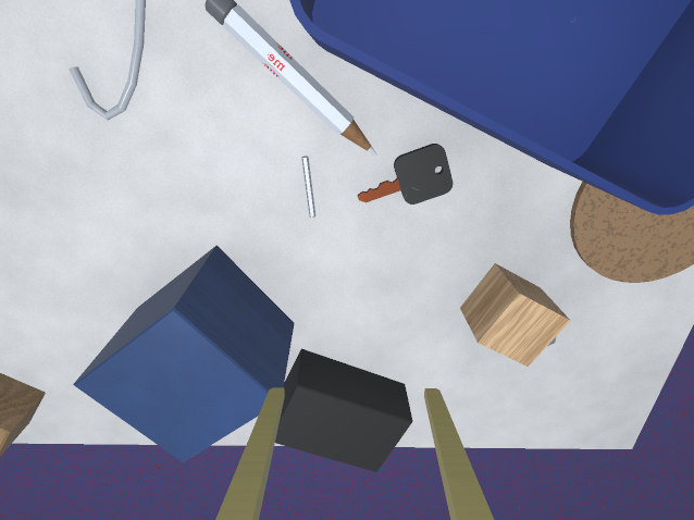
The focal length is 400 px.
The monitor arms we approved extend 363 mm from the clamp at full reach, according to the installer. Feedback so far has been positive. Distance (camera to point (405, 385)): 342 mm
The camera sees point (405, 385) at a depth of 342 mm.
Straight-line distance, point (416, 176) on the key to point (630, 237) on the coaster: 162 mm.
